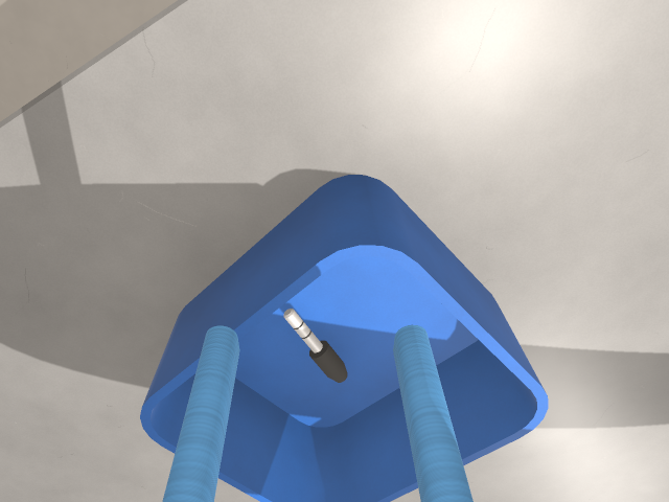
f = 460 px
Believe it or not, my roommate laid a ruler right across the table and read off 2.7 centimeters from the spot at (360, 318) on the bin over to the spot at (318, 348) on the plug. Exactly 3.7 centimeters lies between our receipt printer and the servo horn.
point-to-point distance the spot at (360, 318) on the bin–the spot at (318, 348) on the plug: 2.7 centimeters.
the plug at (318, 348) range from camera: 23.9 centimeters.
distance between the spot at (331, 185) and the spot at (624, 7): 12.4 centimeters.
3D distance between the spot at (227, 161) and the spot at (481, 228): 12 centimeters.
